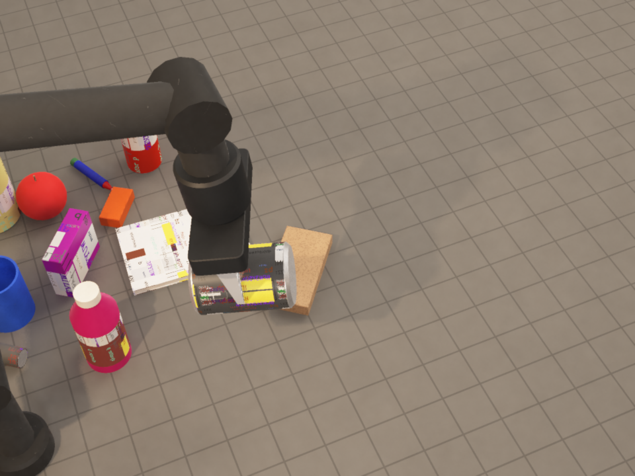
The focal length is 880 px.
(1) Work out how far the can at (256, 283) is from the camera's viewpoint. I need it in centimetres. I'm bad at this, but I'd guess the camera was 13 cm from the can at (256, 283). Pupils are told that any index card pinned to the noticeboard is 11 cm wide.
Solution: 94 cm.
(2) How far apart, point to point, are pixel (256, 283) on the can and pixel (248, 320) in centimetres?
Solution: 23.4 cm.
